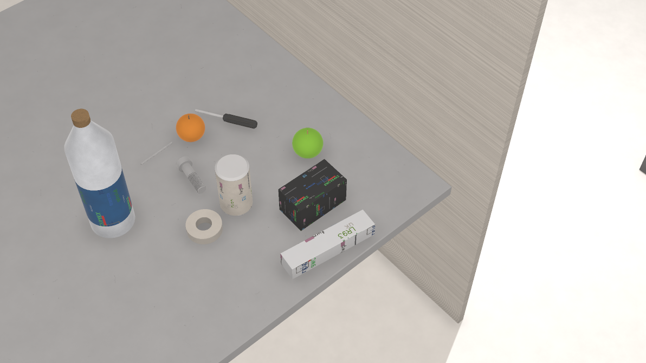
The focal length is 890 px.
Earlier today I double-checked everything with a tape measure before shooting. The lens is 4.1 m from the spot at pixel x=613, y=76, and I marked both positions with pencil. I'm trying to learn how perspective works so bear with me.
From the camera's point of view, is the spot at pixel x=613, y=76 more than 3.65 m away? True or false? true
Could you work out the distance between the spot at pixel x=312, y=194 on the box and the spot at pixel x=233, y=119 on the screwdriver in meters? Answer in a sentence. The distance from the spot at pixel x=312, y=194 on the box to the spot at pixel x=233, y=119 on the screwdriver is 0.4 m.
